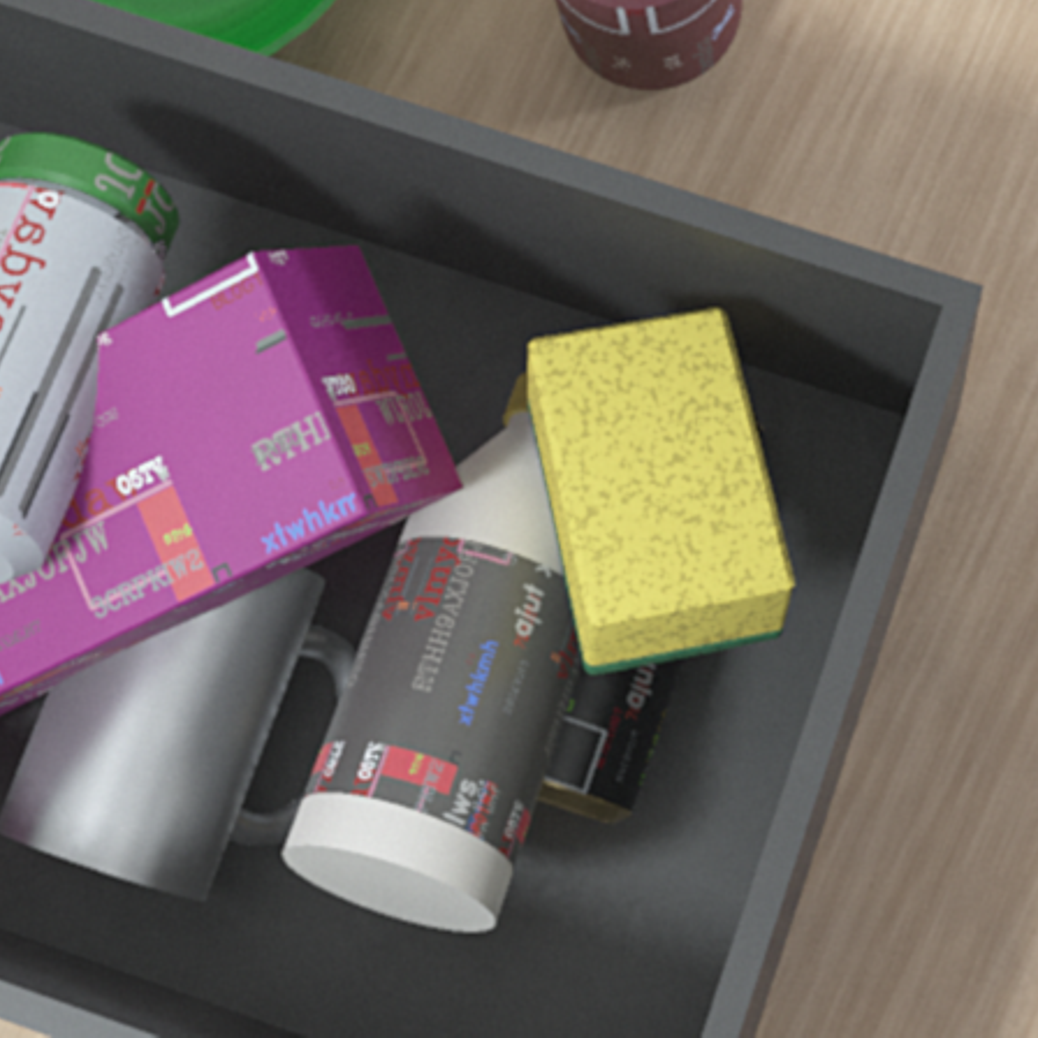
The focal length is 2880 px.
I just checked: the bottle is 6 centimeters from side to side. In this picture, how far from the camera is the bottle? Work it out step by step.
Real span: about 6.0 cm (as stated)
Edge pixels: (374, 613), (574, 687)
Span in pixels = sqrt((574 - 374)^2 + (687 - 613)^2) = 213 px
Depth = focal length * real span / span in pixels = 2880 * 6.0 / 213 = 81.1 cm
